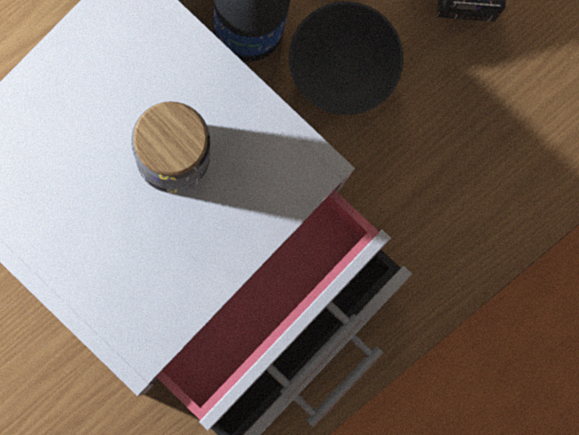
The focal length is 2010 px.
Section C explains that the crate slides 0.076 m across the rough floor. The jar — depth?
About 1.78 m.
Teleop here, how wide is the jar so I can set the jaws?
About 0.07 m.
